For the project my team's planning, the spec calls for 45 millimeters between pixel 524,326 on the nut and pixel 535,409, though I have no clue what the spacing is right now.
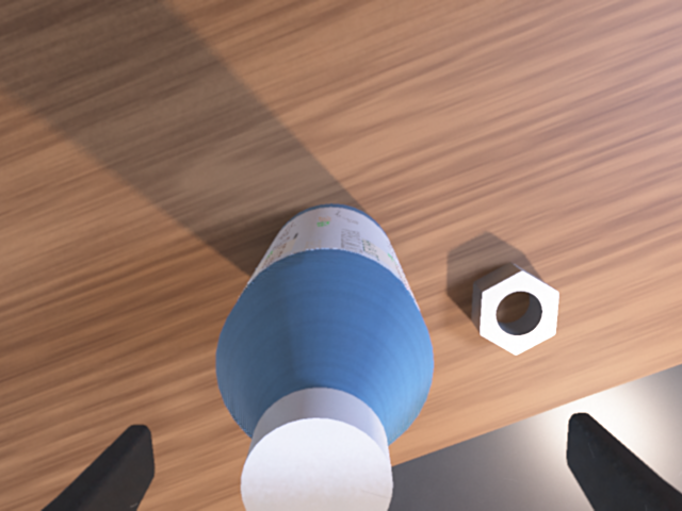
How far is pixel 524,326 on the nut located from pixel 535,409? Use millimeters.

57

